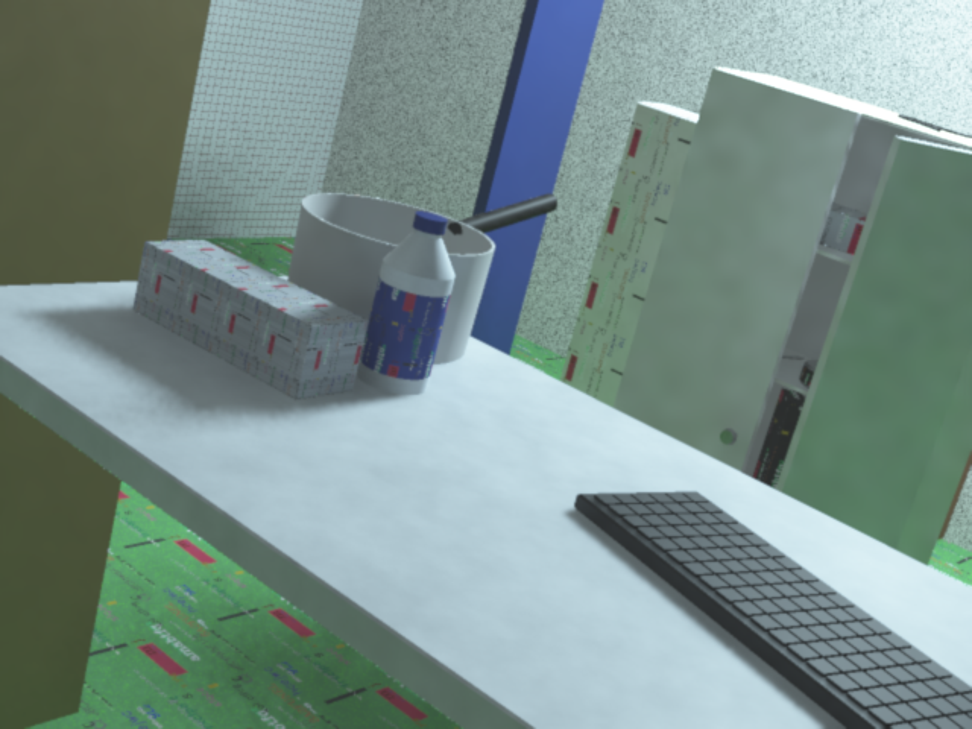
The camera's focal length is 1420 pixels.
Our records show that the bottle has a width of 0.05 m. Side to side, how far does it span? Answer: 0.05 m
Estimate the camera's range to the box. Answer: 0.96 m
